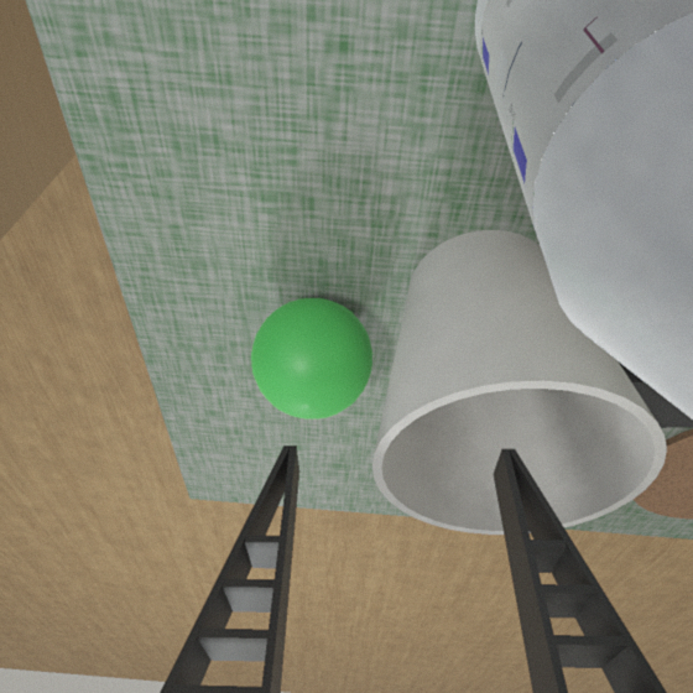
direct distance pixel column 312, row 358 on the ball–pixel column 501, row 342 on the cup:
7.7 centimetres
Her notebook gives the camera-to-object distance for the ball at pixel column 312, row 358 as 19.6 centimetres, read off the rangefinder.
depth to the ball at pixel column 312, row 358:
19.6 centimetres
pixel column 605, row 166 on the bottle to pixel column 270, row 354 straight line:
14.9 centimetres
